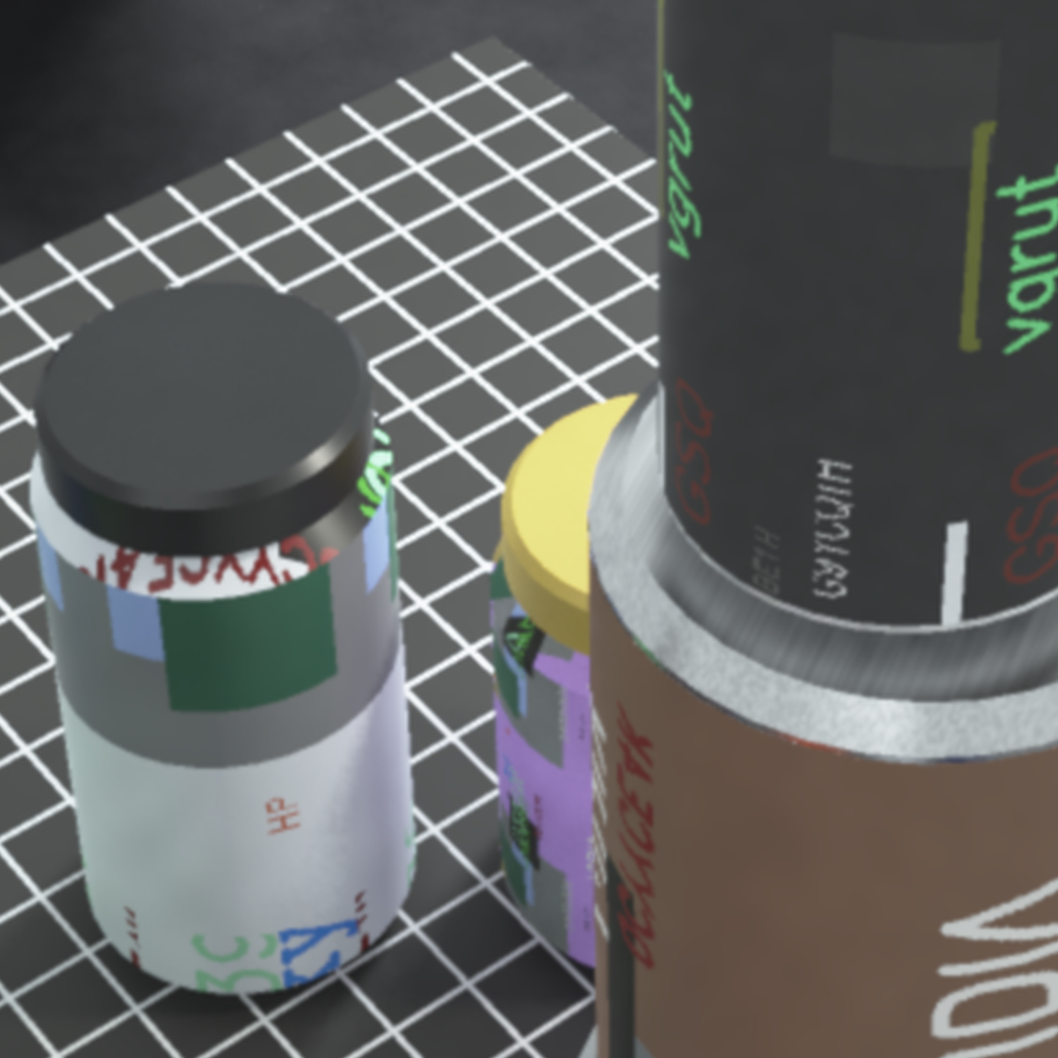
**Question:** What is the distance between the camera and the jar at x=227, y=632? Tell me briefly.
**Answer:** Measured from the camera, the jar at x=227, y=632 is 23.3 inches away.

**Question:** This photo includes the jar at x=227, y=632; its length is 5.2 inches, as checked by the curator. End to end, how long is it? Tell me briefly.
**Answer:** The true length of the jar at x=227, y=632, not its pixel size, is 5.2 inches.

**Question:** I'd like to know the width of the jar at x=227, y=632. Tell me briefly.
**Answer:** Measured across, the jar at x=227, y=632 comes to 2.3 inches.

